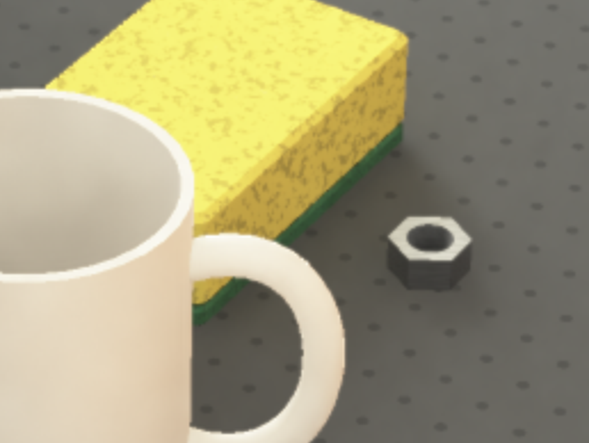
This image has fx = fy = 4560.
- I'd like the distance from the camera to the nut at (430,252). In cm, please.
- 121 centimeters
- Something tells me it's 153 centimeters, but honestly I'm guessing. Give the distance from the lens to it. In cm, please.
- 121 centimeters
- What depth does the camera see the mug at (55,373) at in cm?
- 105 centimeters
